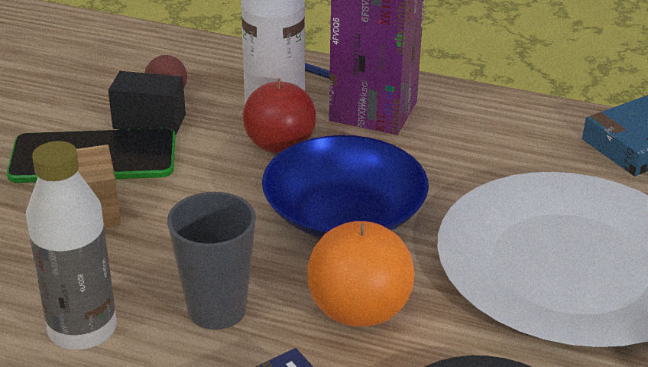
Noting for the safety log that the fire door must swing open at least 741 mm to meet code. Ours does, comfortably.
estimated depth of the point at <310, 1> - 2774 mm
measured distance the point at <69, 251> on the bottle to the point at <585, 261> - 420 mm
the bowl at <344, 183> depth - 1012 mm
